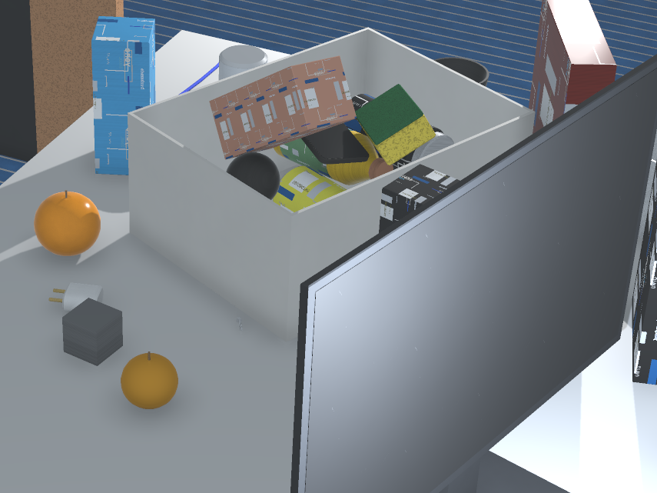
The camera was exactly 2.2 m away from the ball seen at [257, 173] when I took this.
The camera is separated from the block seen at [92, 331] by 2.05 m.
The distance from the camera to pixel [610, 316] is 1.96 m.
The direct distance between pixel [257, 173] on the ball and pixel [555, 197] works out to 0.58 m.
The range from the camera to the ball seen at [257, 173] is 2.2 m.
